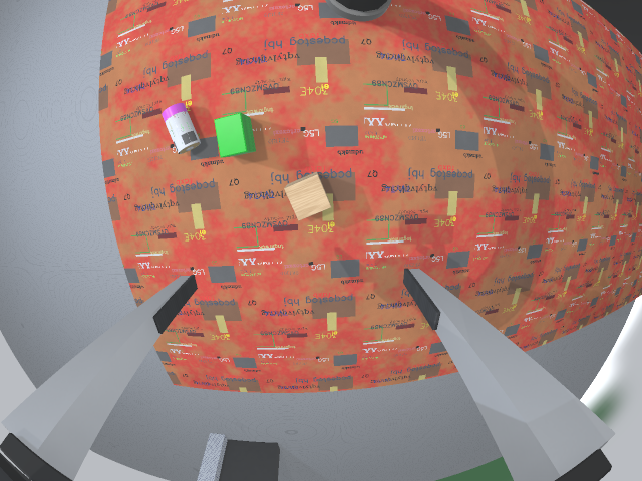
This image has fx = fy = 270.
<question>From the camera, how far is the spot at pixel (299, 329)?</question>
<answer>The spot at pixel (299, 329) sits 41.6 centimetres from the camera.</answer>
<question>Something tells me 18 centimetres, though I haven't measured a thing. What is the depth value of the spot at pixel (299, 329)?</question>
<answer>The spot at pixel (299, 329) is at a depth of 41.6 centimetres.</answer>
